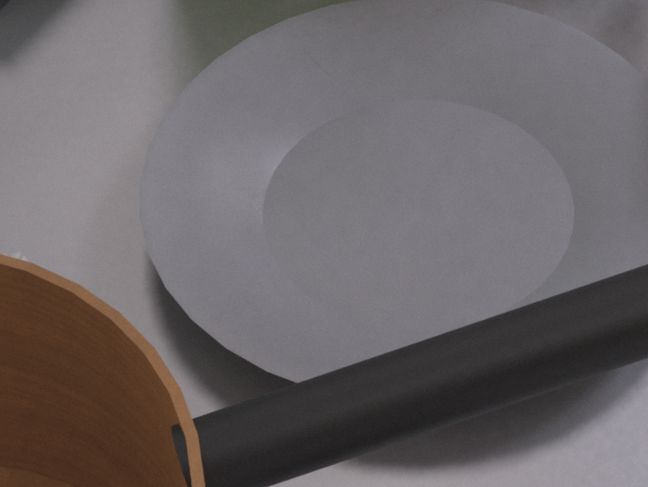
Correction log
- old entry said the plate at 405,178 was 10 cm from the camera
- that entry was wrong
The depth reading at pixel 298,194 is 67 cm.
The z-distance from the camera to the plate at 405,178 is 68 cm.
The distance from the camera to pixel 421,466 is 60 cm.
